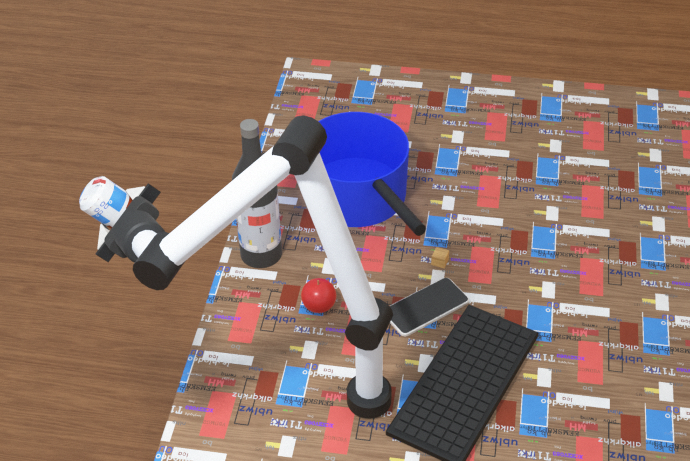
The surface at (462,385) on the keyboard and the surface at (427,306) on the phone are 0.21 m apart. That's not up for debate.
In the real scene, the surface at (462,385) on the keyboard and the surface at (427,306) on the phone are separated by 0.21 m, point to point.
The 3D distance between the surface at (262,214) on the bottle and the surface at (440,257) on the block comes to 0.37 m.
